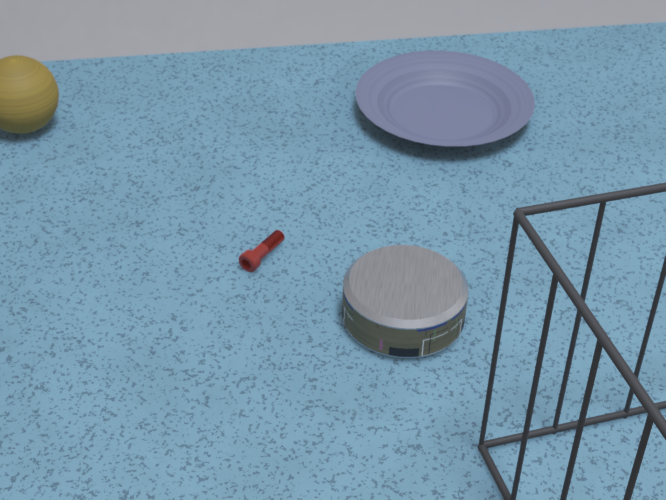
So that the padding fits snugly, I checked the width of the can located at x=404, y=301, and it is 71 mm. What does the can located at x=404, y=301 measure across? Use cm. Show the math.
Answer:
Real span = 7.1 cm, as given
So the width is 7.1 cm.
